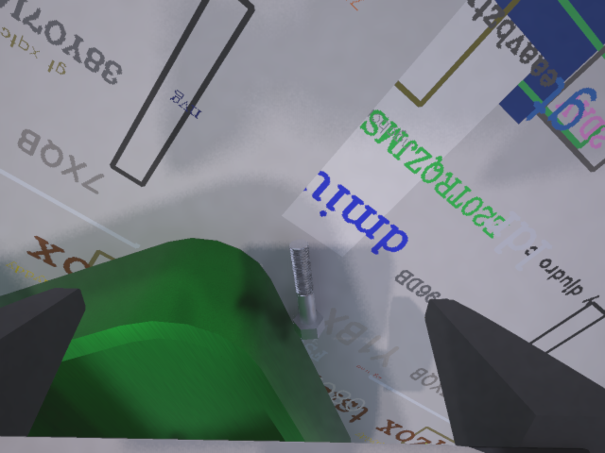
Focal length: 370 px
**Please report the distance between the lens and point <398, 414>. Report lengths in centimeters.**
21.8 centimetres.

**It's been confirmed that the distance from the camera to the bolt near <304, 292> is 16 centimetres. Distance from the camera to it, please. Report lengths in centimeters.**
16 centimetres.

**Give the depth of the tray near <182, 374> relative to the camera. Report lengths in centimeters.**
19.6 centimetres.

